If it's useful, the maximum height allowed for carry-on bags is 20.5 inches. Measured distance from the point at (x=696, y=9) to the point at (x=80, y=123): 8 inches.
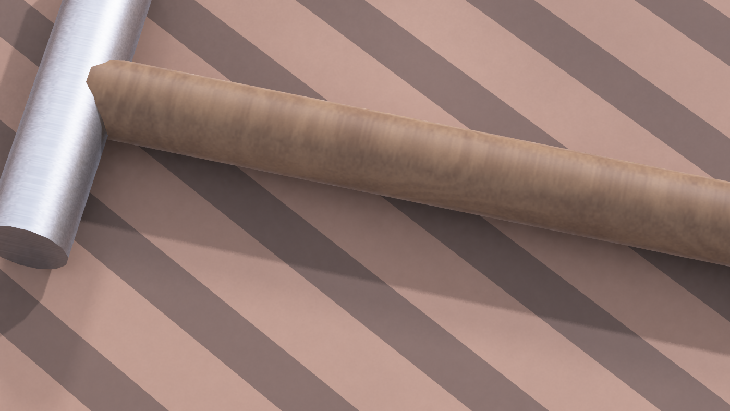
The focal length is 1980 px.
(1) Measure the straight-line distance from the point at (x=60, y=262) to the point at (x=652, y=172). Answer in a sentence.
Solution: I get 7 inches.
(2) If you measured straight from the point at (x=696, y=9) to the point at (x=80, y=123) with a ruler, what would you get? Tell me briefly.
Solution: Using the given value, 8 inches.
